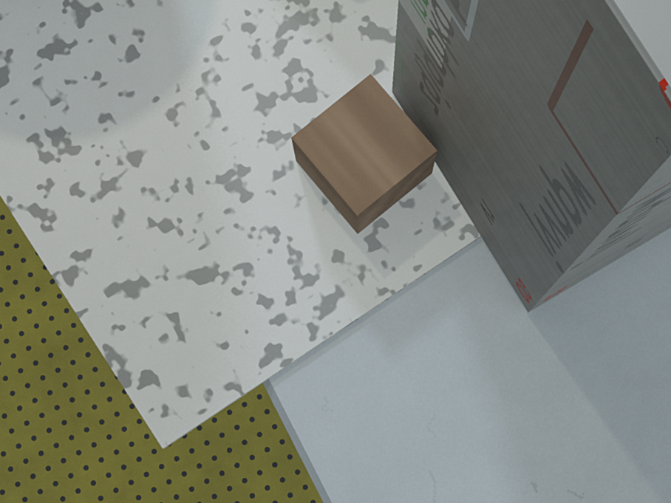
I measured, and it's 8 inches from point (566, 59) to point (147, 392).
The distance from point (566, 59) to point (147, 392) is 8 inches.
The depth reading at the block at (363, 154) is 15 inches.
